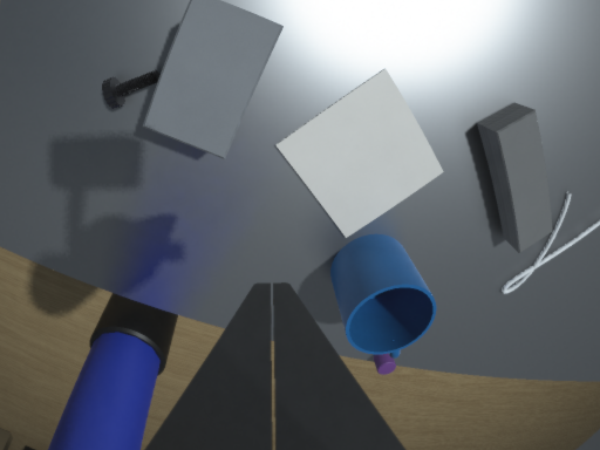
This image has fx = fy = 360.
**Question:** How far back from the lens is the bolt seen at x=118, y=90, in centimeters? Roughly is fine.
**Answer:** 23 centimeters.

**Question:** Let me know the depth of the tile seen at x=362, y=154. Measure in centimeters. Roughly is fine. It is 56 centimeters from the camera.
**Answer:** 56 centimeters.

